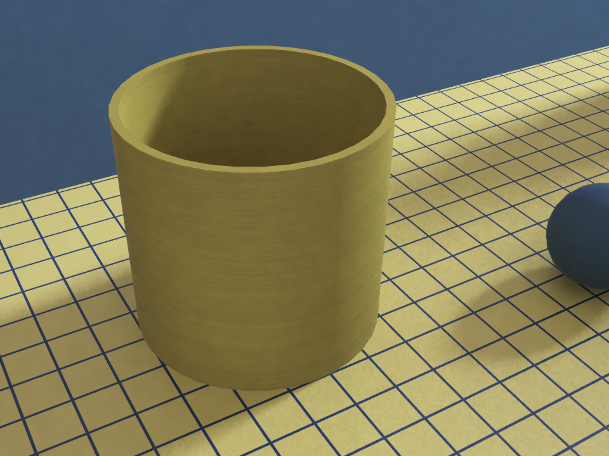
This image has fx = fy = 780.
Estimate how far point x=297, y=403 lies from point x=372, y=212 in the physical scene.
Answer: 2.6 inches.
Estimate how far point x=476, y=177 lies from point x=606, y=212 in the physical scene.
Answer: 3.7 inches.
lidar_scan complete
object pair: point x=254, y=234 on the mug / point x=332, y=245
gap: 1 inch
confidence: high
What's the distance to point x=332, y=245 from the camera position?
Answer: 9.1 inches.
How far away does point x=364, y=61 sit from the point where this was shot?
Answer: 33.8 inches.
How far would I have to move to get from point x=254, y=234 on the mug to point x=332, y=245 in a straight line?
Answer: 1 inch.
